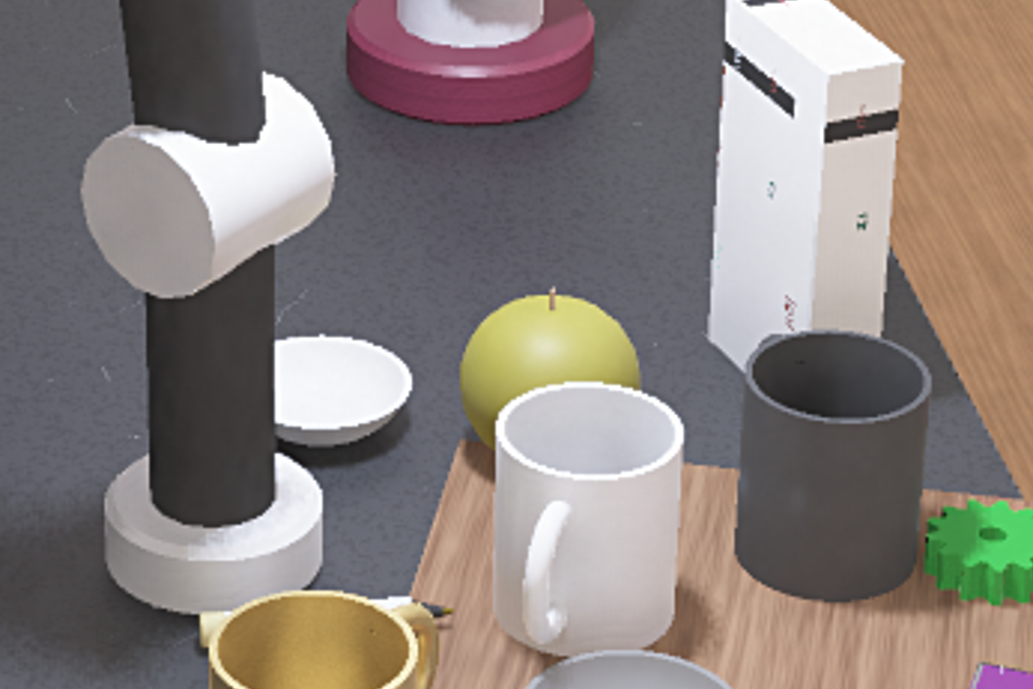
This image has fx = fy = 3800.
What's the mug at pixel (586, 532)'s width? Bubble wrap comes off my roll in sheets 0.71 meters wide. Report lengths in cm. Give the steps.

Distance ~ 156.7 cm
Edge pixels: (497, 516), (676, 522)
Apparent size = sqrt((676 - 497)**2 + (522 - 516)**2) = 179 px
True size = distance * apparent size / focal length = 156.7 * 179 / 3800 = 7.4 cm
